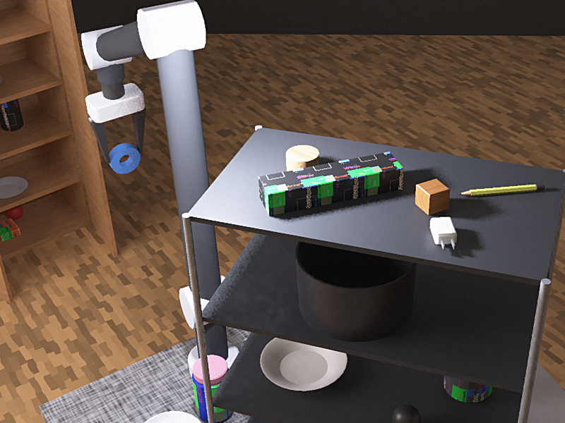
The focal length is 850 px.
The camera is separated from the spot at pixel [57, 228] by 315.2 cm.
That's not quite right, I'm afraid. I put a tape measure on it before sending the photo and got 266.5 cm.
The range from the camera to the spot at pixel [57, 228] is 266.5 cm.
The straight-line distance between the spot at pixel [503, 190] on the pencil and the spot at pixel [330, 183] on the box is 19.8 cm.
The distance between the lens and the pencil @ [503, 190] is 96.3 cm.
